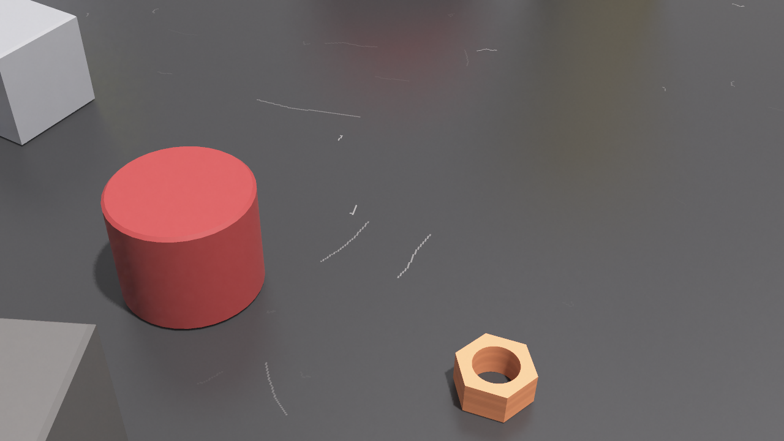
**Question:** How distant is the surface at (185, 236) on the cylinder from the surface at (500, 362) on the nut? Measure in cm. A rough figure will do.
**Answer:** 7 centimetres

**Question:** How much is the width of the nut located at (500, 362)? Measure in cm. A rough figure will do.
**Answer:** 2 centimetres

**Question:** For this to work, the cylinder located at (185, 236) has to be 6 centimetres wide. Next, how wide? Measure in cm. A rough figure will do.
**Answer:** 3 centimetres

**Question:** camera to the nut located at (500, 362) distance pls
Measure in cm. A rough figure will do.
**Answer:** 20 centimetres

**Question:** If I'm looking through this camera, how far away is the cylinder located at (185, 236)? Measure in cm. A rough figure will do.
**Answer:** 20 centimetres

